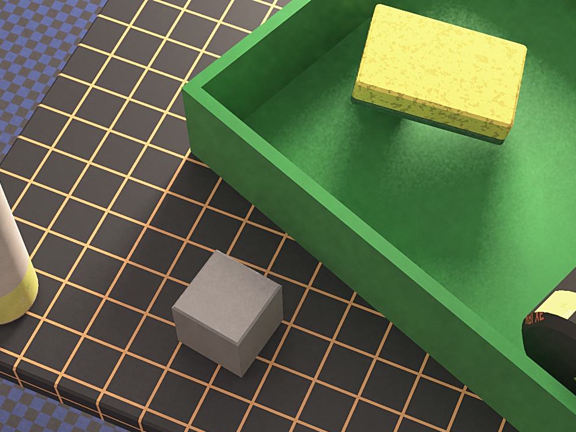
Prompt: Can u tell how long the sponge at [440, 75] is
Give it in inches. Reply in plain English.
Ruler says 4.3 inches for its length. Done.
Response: It's 4.3 inches, as stated.

